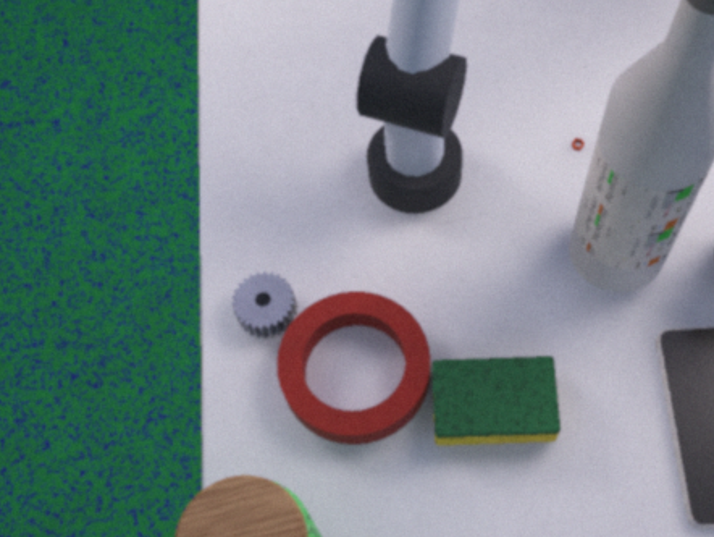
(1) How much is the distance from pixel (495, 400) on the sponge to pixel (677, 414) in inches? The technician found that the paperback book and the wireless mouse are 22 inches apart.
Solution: Around 5.3 inches, point to point.
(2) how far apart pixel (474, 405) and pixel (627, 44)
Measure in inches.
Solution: About 14.6 inches.
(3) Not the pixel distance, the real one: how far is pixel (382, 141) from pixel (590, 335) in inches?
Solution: Around 8.8 inches, point to point.
